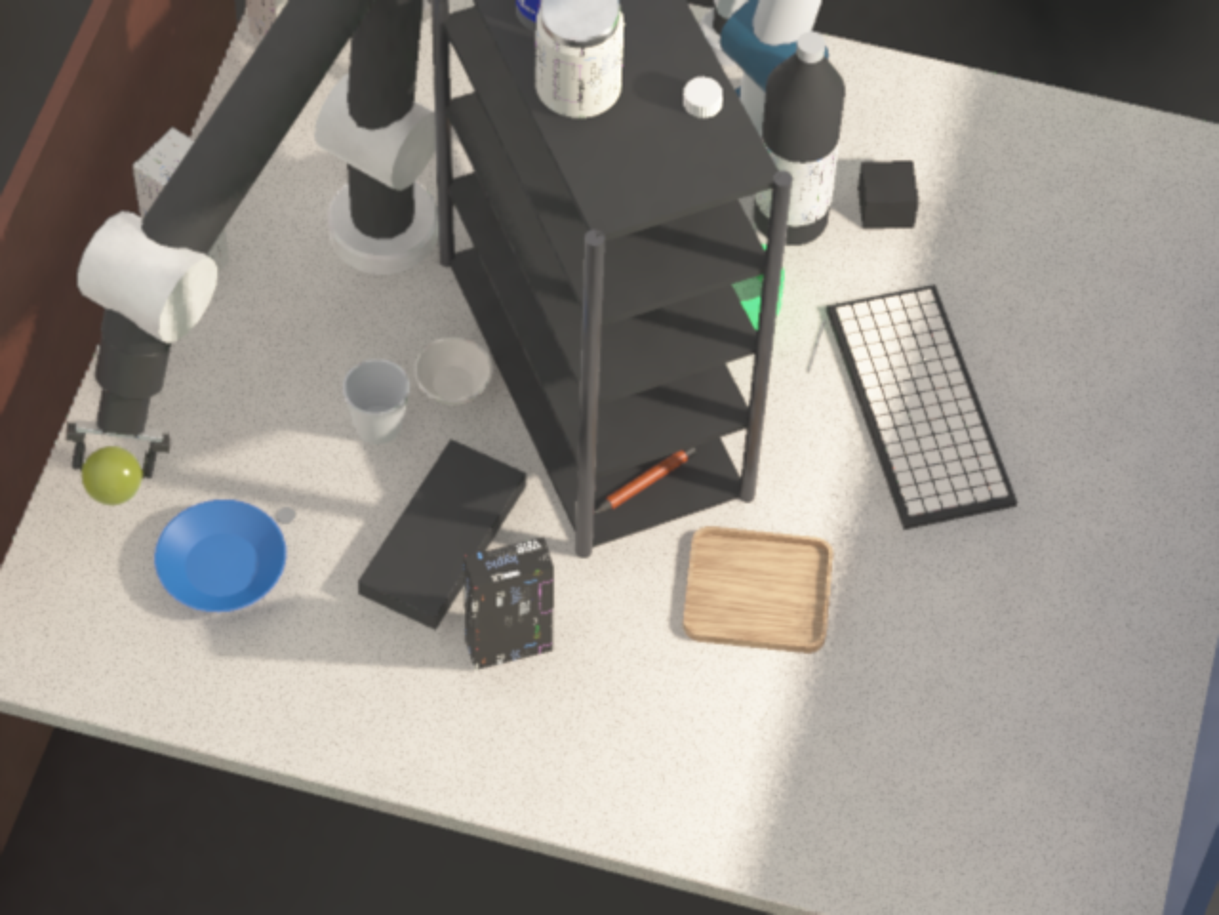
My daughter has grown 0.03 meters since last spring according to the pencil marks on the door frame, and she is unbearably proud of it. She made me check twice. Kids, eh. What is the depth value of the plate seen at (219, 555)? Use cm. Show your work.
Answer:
Actual size ≈ 14.0 cm
Edge pixels: (155, 555), (286, 555)
Apparent size = 286 - 155 = 131 px
Focal length ≈ 3290 px
Distance from the camera = focal length * actual size / apparent size = 3290 * 14.0 / 131 = 351.6 cm
